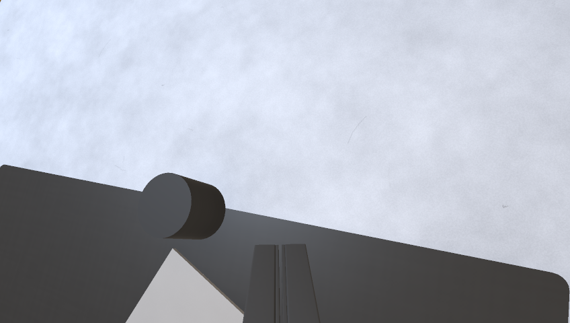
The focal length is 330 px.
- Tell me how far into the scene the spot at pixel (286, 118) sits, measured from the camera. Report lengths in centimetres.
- 28 centimeters.
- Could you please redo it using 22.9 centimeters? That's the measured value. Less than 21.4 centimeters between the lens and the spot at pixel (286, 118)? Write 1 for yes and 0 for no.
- 0
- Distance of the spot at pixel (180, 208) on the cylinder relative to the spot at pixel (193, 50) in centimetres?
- 14.3 centimeters.
